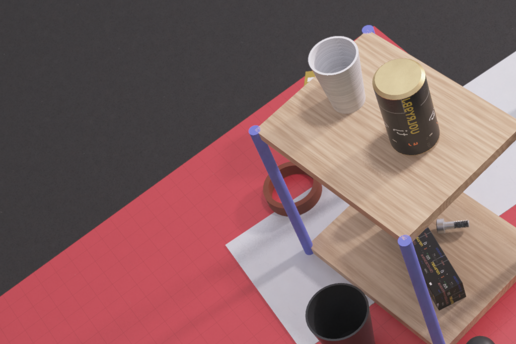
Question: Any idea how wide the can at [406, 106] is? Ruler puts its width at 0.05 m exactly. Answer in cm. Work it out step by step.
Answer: Actual span ≈ 5.0 cm (as stated)
There's nothing to calculate: the width is 5.0 cm.
